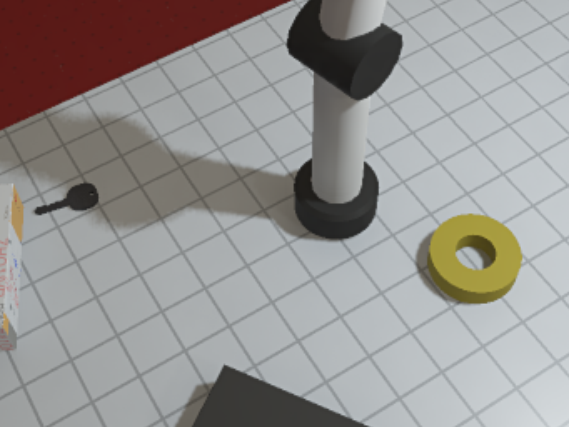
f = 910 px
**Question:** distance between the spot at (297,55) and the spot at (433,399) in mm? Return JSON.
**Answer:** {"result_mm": 272}

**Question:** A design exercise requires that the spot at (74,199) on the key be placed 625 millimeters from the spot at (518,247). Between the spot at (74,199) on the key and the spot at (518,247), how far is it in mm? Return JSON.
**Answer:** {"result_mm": 370}

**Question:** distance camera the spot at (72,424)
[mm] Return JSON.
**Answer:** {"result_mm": 675}

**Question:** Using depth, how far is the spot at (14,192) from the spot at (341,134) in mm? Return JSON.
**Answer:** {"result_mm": 281}

